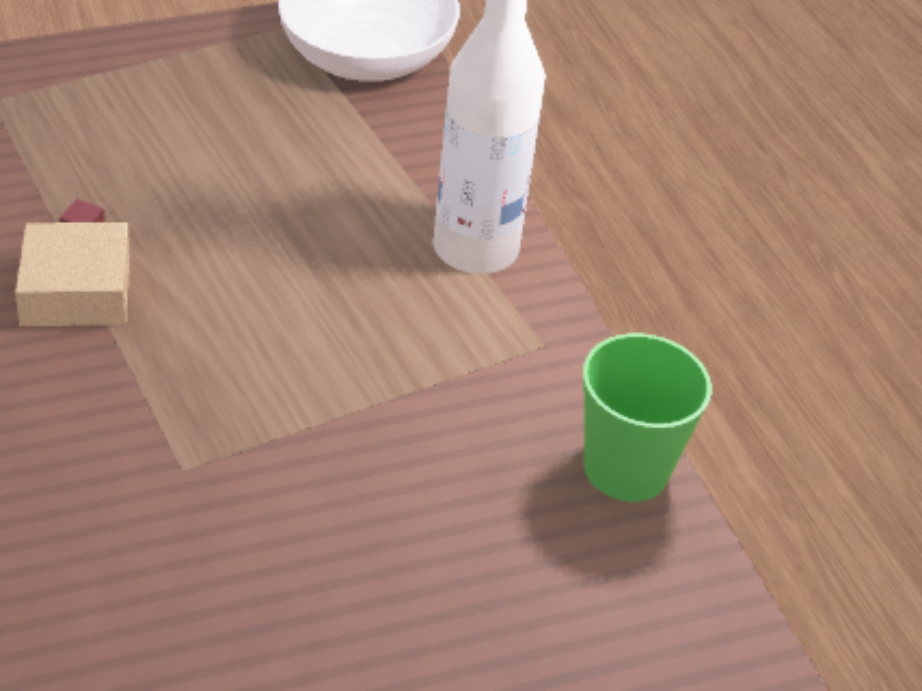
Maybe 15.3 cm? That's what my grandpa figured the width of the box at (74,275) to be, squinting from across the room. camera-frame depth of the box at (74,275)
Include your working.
Physical size ≈ 9.0 cm
Edge pixels: (18, 274), (128, 274)
Size in pixels = 128 - 18 = 110 px
Focal length ≈ 1560 px
Distance = focal length × physical size / size in pixels = 1560 × 9.0 / 110 = 127.6 cm
